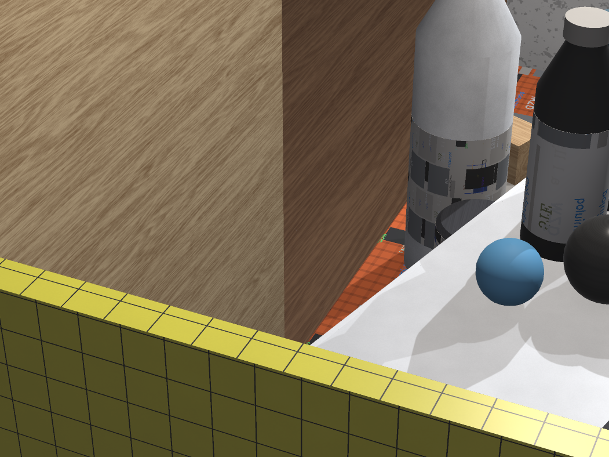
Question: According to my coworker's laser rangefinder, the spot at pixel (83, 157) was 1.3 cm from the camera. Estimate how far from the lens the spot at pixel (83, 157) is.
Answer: I think there's been a mix-up: it looks like 1.326 m, not 1.3 cm.

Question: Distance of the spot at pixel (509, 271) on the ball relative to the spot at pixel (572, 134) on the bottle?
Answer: 0.095 m

